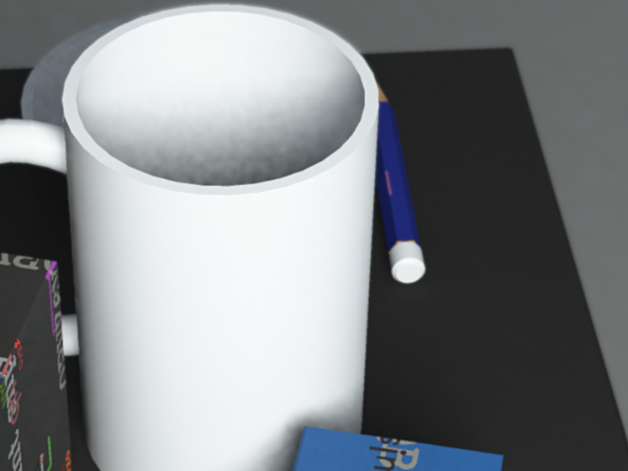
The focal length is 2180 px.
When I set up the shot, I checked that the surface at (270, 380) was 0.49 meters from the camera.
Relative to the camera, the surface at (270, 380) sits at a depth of 0.49 meters.
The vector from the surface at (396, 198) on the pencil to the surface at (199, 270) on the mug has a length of 0.14 meters.
